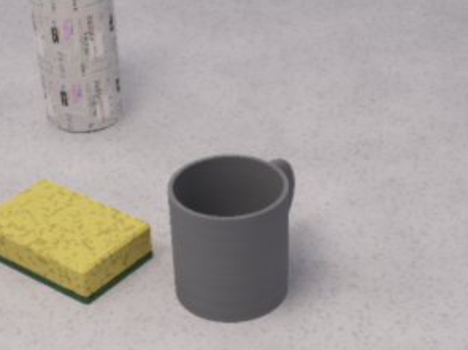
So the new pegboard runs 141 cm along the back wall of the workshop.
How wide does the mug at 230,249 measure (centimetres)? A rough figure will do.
7 cm.
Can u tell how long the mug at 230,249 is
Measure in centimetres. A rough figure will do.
11 cm.
